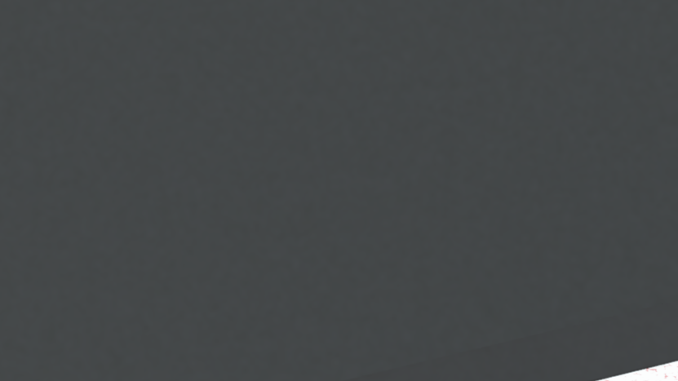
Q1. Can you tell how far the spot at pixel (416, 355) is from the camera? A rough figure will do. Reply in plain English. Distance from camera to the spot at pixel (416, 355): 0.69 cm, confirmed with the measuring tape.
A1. Roughly 0.69 m. The 0.69 cm figure must have the wrong number or unit.

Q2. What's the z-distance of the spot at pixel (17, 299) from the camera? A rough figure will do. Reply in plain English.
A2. Roughly 0.66 m from the viewpoint.

